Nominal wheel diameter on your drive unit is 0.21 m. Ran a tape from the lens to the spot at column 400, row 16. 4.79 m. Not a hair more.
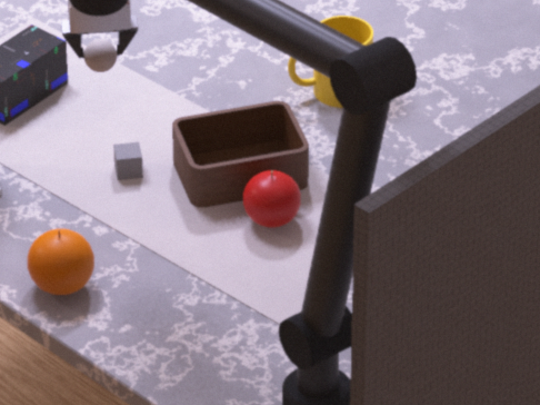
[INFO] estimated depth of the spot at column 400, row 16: 4.79 m
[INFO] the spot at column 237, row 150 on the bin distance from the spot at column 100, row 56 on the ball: 0.42 m
